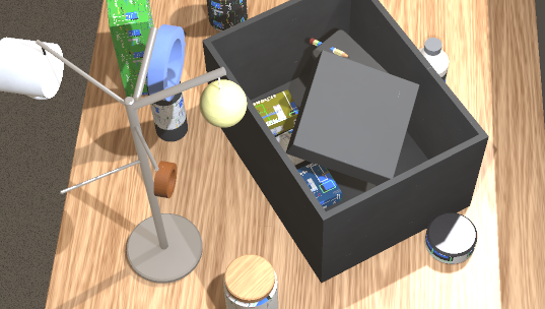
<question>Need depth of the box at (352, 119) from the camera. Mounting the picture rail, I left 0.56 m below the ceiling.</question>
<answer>about 1.72 m</answer>
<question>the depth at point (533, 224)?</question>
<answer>about 1.85 m</answer>
